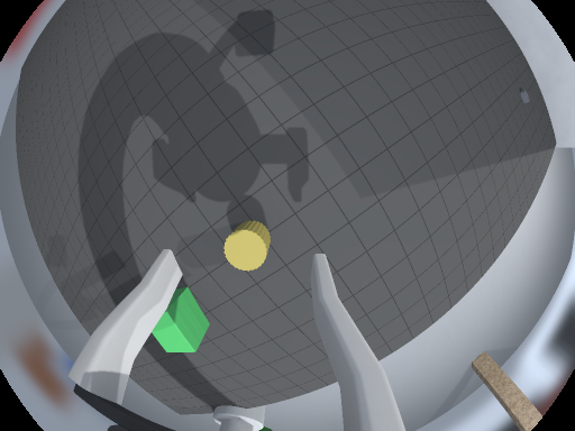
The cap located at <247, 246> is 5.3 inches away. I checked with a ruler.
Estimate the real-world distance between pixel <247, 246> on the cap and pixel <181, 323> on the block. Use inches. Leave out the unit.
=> 3.8
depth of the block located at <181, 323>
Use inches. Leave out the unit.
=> 5.6
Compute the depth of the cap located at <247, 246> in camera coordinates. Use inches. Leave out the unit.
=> 5.3
